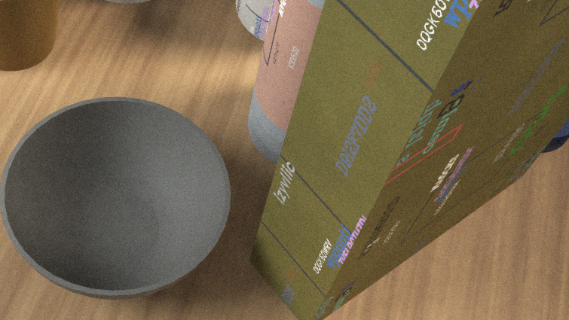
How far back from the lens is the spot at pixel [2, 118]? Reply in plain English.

The depth is 53.3 cm.

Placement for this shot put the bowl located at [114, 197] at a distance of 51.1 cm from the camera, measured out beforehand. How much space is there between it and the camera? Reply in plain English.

That's 51.1 cm.

